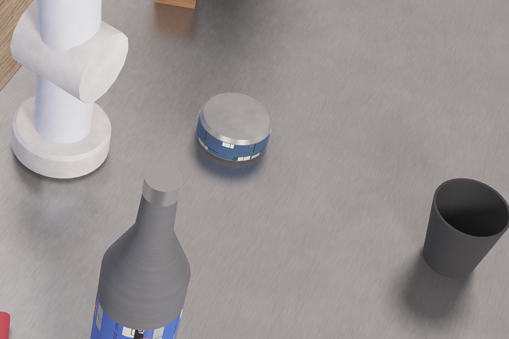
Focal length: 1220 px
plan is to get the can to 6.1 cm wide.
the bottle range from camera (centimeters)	99.4
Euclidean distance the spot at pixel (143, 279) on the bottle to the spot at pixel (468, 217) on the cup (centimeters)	48.6
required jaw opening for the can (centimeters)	8.4
